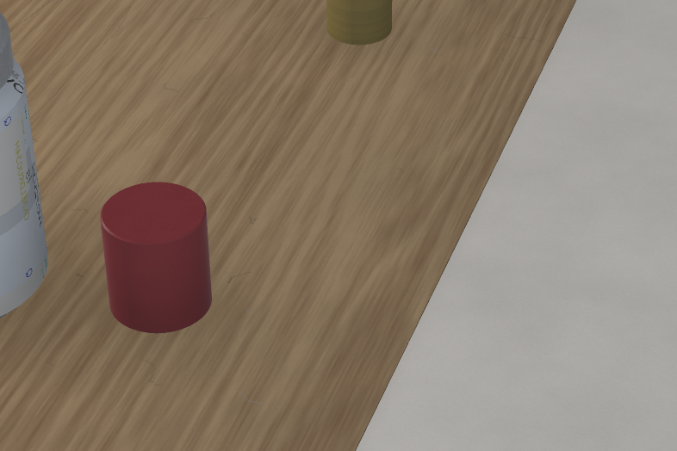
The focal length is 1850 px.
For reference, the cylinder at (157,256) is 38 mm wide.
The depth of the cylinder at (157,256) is 668 mm.
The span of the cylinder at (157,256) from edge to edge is 38 mm.
